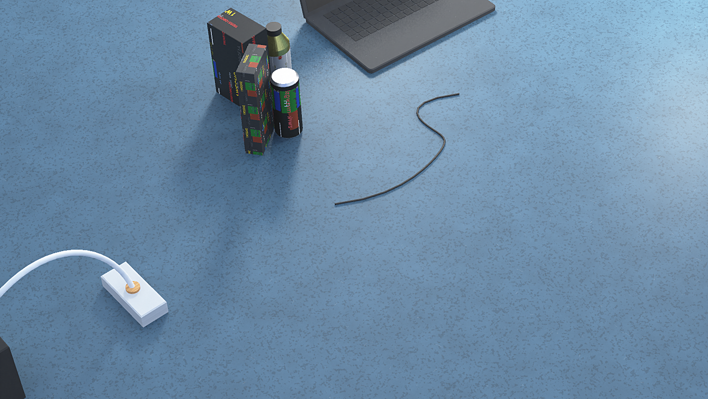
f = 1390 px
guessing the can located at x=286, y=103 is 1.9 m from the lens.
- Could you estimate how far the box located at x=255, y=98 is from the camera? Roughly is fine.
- 2.5 m, roughly.
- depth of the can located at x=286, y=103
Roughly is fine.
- 2.5 m.
